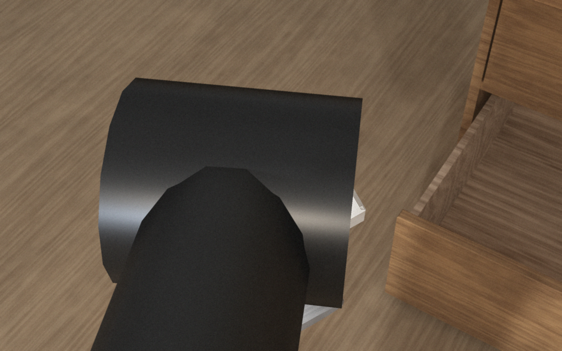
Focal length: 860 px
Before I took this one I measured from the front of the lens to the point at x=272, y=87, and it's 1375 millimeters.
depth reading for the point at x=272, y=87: 1375 millimeters.
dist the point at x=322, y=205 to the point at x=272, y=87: 971 millimeters.
